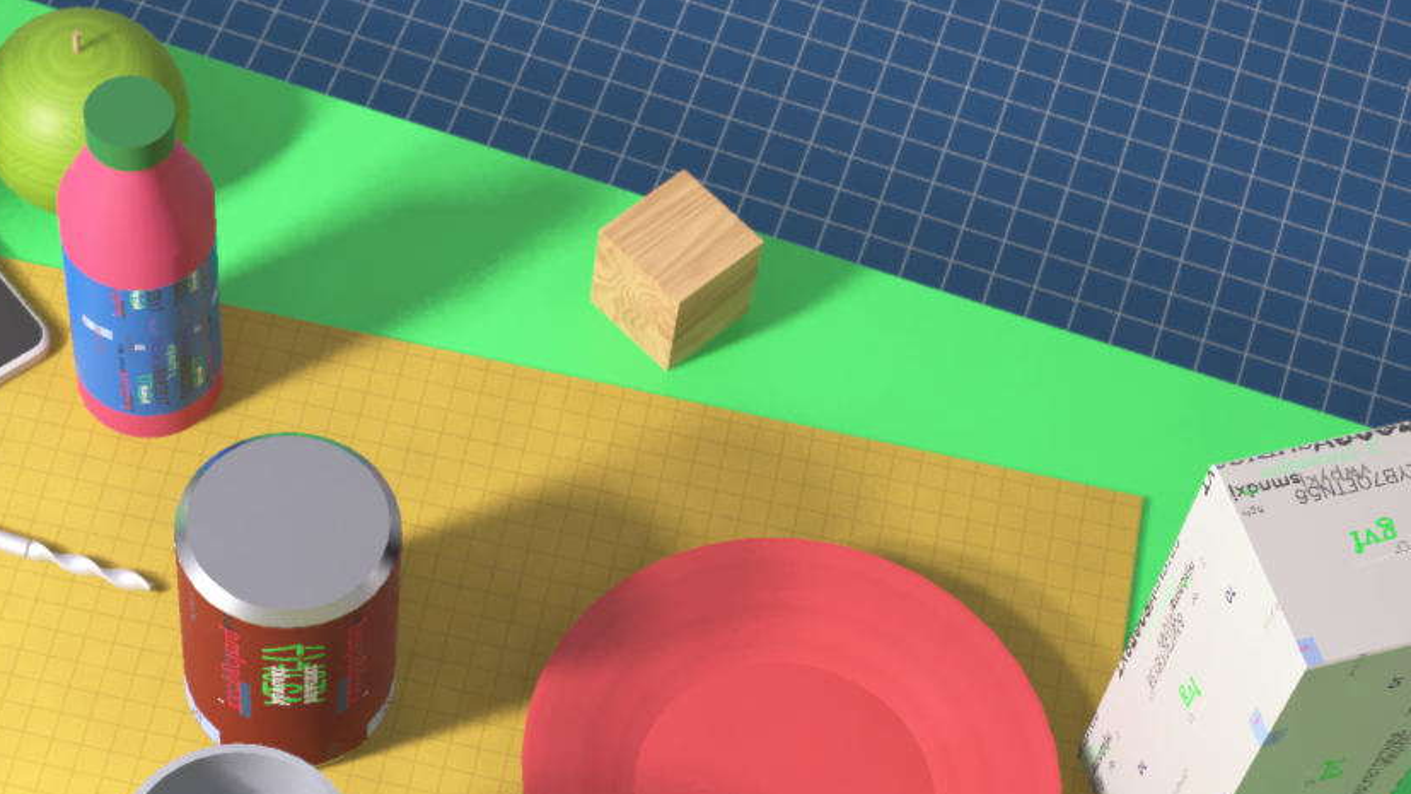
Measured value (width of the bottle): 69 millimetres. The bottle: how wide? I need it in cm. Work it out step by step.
Physical span = 6.9 cm (given)
No estimate is needed, so the answer is 6.9 cm.
